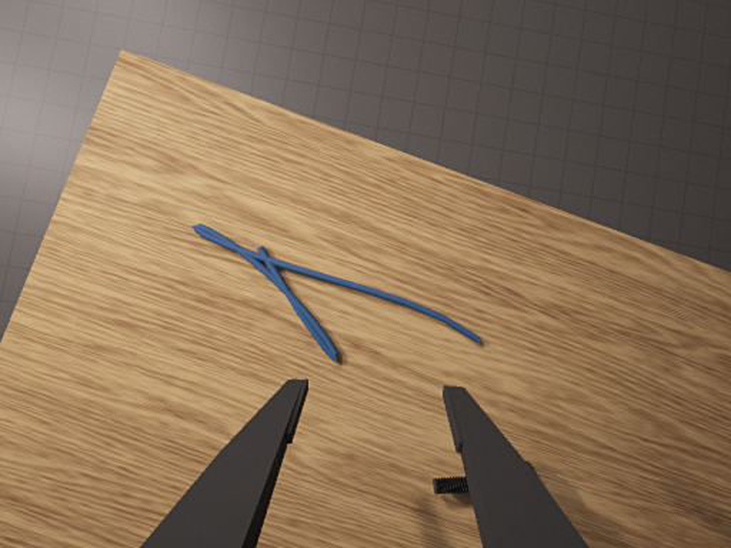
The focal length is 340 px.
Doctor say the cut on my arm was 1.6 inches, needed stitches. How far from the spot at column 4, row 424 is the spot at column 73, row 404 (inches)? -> 1.8 inches.
